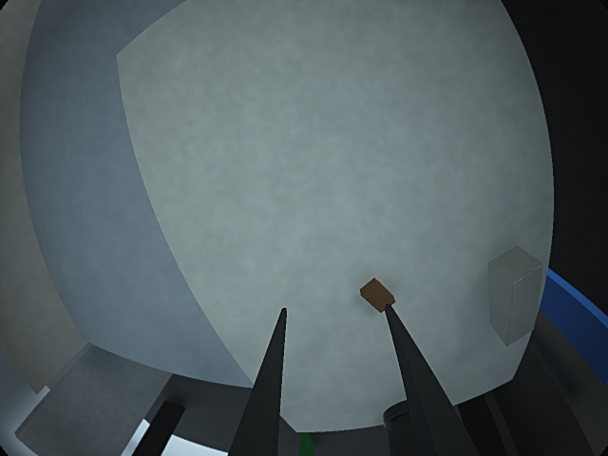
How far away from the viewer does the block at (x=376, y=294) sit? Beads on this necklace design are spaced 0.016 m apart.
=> 0.186 m.
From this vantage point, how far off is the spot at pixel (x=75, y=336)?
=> Approximately 0.329 m.
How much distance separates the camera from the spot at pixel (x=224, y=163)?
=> Close to 0.176 m.
